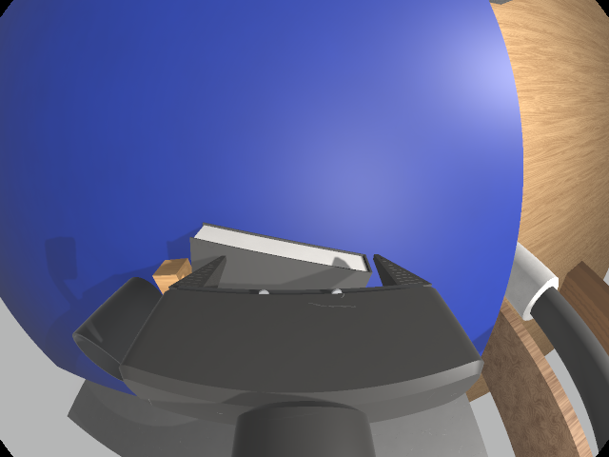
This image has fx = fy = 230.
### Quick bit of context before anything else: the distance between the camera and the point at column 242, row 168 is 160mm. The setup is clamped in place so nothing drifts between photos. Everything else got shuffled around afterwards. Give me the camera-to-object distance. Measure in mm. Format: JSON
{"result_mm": 160}

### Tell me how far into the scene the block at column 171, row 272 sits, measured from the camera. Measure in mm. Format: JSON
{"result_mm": 176}

